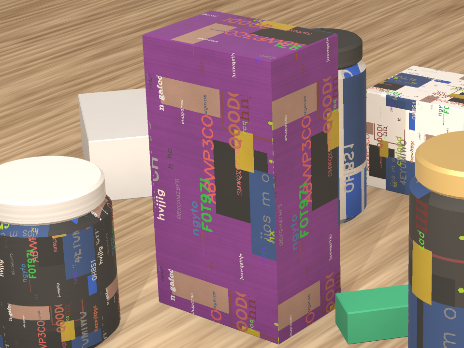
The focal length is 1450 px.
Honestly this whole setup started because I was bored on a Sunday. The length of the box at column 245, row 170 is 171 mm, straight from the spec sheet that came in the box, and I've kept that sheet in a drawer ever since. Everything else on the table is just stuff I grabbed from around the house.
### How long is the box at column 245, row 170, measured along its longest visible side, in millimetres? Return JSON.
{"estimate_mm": 171}

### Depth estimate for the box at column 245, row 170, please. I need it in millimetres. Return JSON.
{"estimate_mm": 749}

